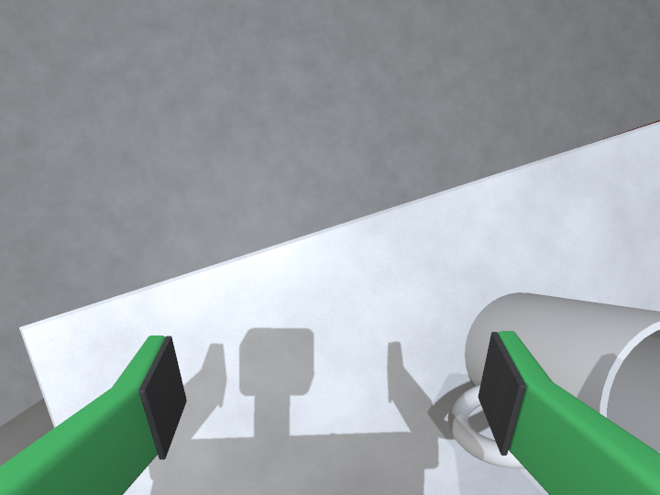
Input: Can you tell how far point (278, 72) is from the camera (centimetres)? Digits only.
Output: 113.4
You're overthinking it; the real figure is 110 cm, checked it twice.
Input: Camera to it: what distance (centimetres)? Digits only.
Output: 110
